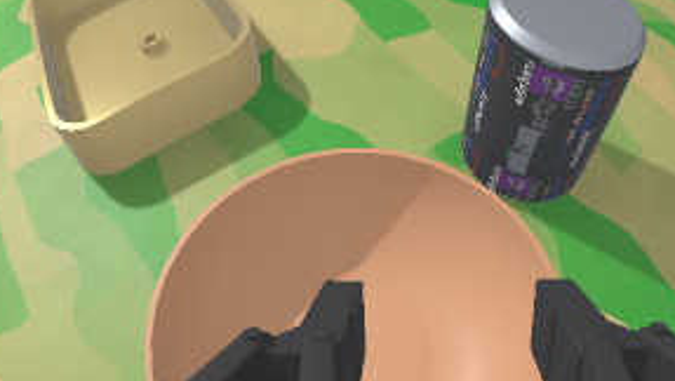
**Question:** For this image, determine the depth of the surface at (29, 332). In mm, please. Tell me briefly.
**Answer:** Around 257 millimeters.

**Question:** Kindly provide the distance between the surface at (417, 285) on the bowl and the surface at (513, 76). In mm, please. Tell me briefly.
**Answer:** About 109 millimeters apart.

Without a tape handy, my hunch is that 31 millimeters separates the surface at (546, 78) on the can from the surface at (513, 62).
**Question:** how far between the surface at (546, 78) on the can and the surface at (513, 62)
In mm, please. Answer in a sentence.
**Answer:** It comes to 16 millimeters.

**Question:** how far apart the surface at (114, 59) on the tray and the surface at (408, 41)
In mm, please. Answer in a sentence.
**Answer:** They're about 216 millimeters apart.

